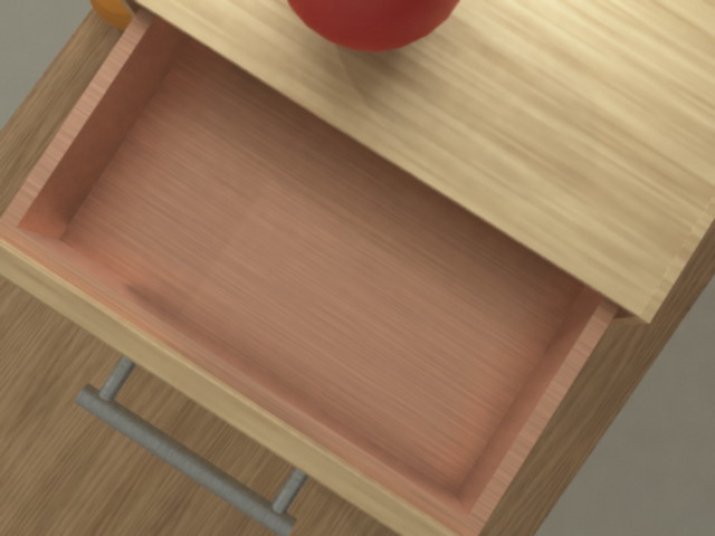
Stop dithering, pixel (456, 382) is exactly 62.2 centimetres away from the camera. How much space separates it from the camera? 62.2 centimetres
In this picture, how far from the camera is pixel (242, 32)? 53.4 centimetres
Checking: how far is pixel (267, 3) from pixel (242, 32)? 2.1 centimetres
